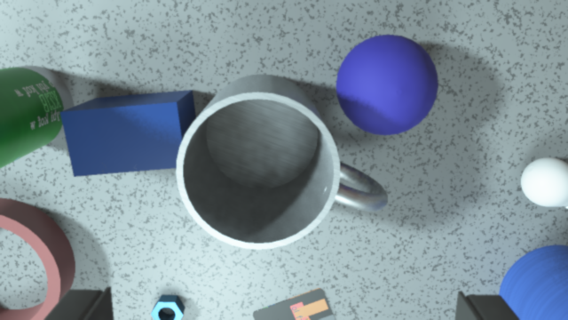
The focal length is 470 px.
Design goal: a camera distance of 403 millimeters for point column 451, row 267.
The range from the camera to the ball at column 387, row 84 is 243 millimeters.
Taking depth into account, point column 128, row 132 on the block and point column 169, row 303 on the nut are 136 millimeters apart.
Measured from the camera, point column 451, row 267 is 335 millimeters away.
